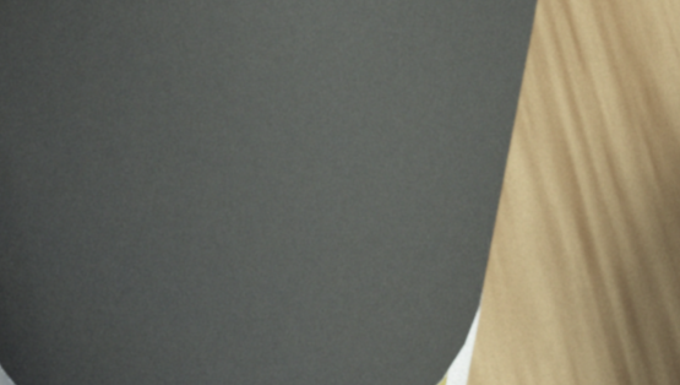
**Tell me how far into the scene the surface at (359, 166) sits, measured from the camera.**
Around 248 millimeters

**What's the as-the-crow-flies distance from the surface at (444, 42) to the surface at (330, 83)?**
Around 17 millimeters

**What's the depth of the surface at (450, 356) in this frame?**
Around 318 millimeters

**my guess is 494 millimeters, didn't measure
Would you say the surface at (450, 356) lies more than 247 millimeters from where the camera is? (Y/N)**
Y

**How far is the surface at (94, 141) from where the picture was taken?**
Around 244 millimeters

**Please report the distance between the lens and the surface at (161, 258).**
Around 256 millimeters

